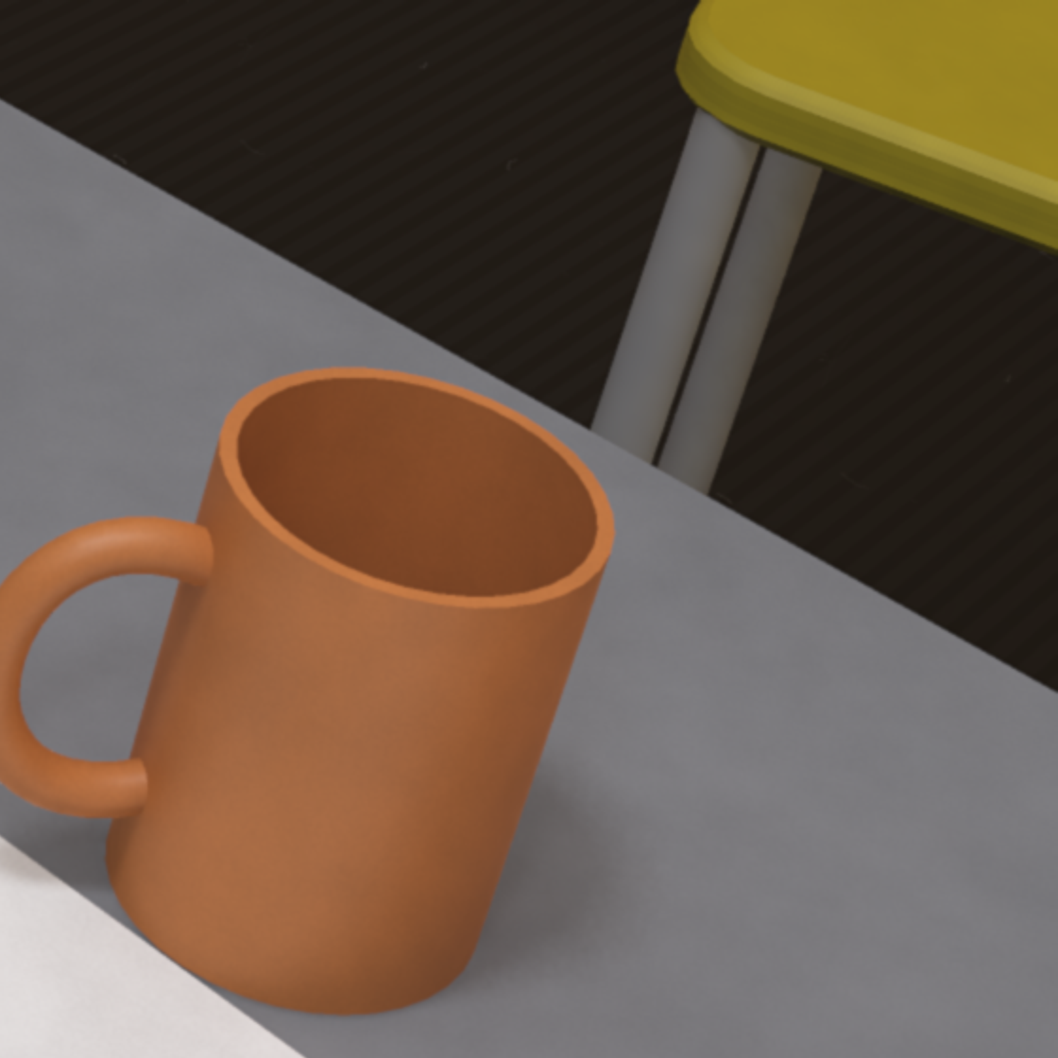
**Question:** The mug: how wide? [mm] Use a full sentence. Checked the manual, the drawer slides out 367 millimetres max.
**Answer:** The mug measures 97 millimetres across.

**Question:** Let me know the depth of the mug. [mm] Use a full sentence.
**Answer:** Measured from the camera, the mug is 828 millimetres away.

